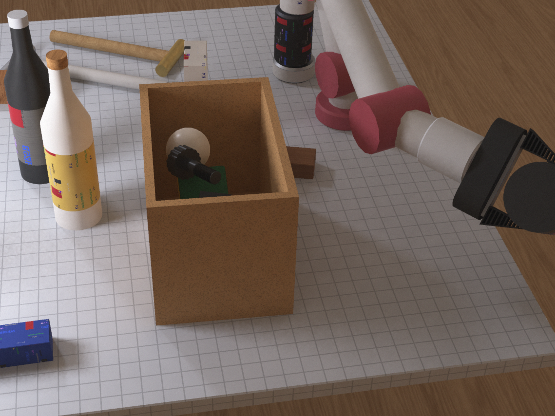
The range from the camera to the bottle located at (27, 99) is 150 cm.
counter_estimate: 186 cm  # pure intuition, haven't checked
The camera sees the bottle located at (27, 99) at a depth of 150 cm.
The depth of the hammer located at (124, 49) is 193 cm.
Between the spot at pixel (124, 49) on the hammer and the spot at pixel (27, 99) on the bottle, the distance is 46 cm.
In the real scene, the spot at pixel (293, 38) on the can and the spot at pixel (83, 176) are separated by 56 cm, point to point.
